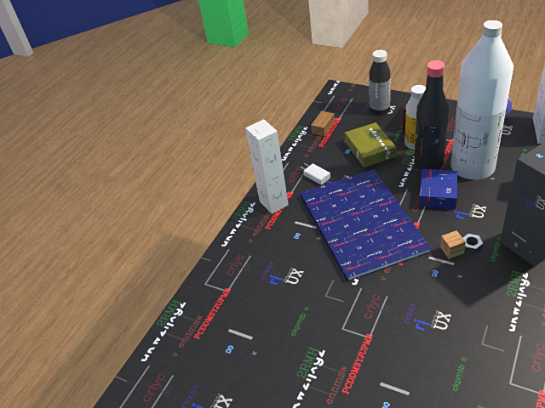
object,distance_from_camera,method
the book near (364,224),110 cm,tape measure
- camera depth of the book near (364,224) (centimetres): 110
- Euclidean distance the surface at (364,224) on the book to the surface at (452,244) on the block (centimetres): 16.7
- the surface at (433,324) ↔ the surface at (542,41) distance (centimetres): 245.4
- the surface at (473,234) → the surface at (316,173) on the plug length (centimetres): 33.4
